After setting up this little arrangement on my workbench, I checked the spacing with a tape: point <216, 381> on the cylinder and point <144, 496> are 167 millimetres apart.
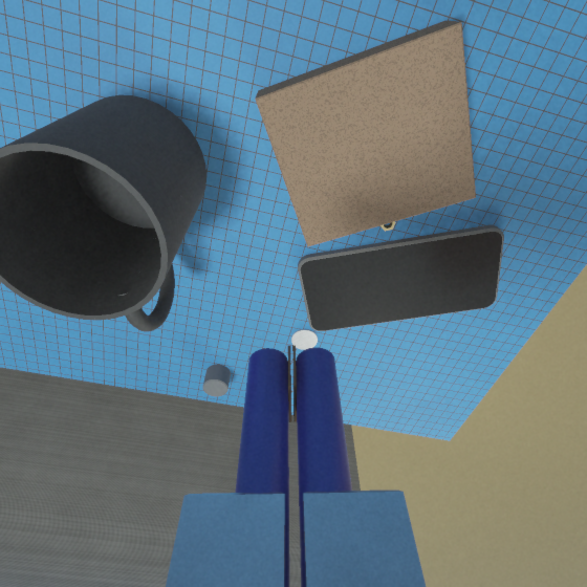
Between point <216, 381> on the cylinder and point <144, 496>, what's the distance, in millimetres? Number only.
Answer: 167
